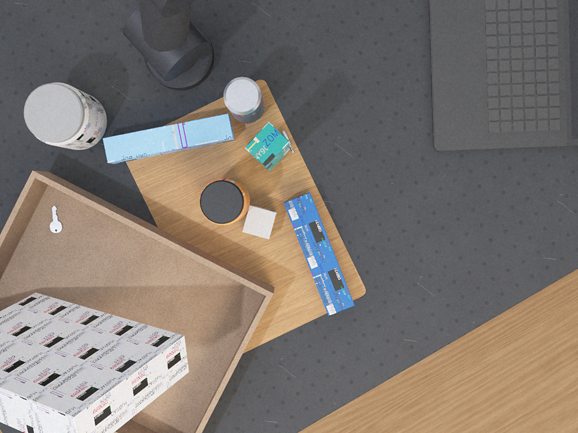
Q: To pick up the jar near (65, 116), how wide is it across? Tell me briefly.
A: About 8.6 cm across.
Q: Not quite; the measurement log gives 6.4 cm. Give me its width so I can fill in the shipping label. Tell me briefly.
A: 6.4 cm
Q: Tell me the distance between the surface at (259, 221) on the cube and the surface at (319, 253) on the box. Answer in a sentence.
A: I get 7.7 cm.
